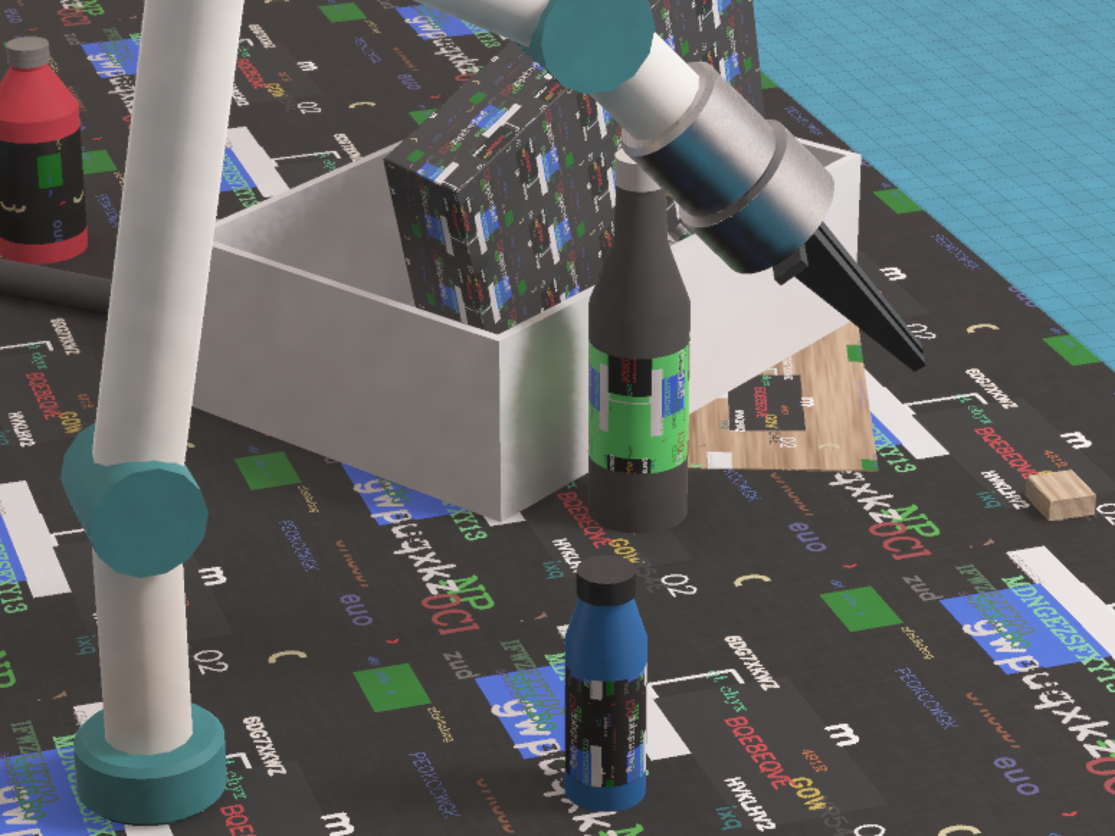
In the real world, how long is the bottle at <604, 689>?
0.14 metres.
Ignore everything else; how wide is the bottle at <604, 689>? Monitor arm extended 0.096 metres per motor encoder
0.04 metres.
